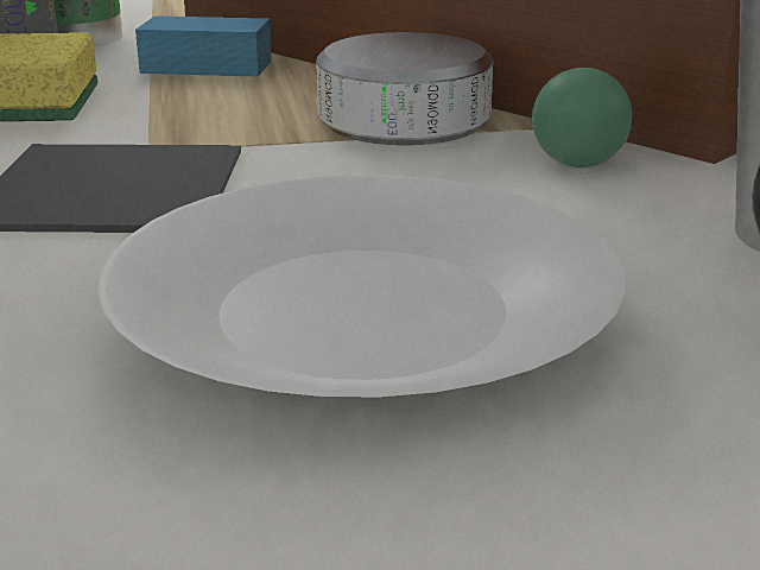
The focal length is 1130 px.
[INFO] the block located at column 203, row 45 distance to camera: 62.9 centimeters
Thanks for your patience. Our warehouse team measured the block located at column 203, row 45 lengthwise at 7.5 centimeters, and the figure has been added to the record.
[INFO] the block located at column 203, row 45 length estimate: 7.5 centimeters
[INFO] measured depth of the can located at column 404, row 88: 50.9 centimeters
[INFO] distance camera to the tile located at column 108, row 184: 47.2 centimeters
